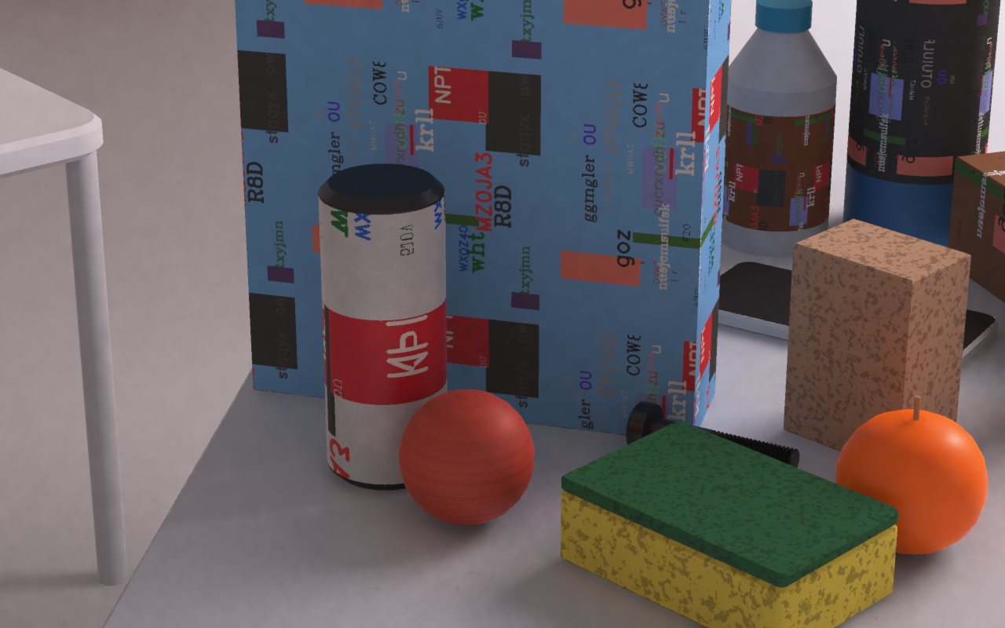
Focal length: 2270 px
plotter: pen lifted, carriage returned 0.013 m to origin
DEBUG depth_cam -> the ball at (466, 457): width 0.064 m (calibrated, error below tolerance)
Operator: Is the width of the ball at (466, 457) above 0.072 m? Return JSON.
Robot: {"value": false}
